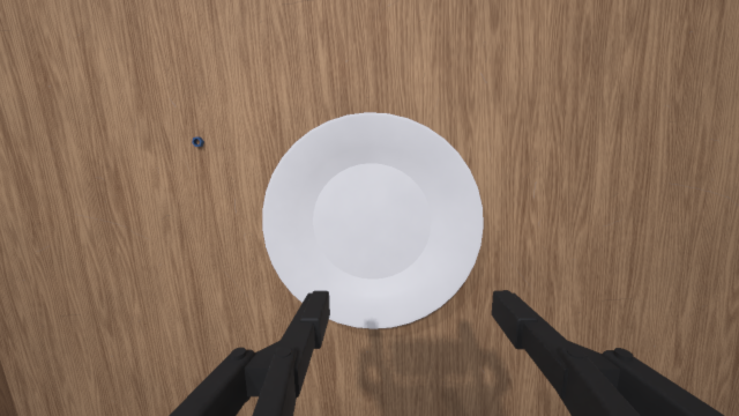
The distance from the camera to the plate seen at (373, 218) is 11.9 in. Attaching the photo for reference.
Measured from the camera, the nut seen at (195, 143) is 11.8 in away.
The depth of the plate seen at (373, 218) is 11.9 in.
